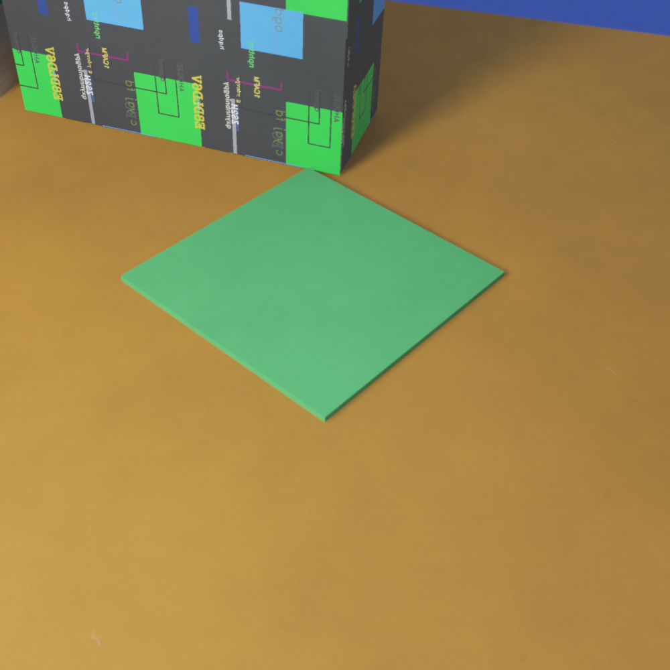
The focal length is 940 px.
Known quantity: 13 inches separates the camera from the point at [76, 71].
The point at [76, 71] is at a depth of 13 inches.
